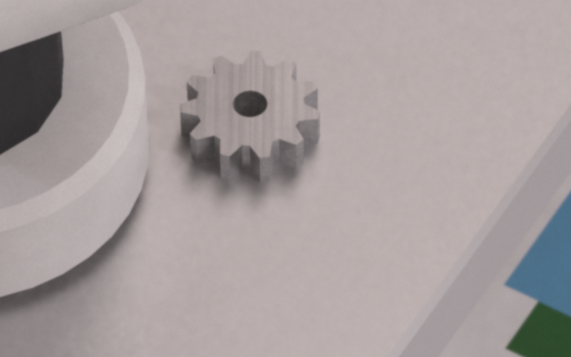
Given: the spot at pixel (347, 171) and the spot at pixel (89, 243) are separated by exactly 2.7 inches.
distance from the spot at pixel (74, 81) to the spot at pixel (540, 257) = 29.9 inches
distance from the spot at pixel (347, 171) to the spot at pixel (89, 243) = 2.7 inches
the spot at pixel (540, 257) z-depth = 63.1 inches
